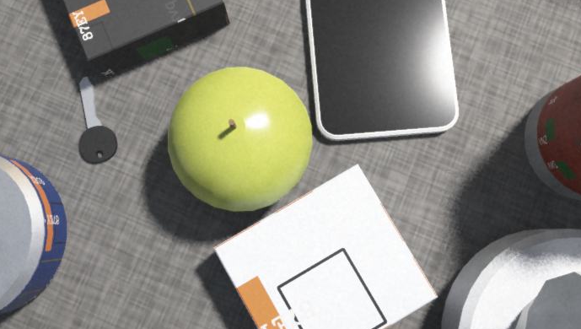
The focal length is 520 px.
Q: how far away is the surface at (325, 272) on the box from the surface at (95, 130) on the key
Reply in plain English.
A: I get 14.6 cm.
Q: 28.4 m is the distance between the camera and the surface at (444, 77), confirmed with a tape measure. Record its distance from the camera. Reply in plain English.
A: I think there's been a mix-up: it looks like 28.4 cm, not 28.4 m.
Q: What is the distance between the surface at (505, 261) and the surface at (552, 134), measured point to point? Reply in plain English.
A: It's about 6.7 cm.
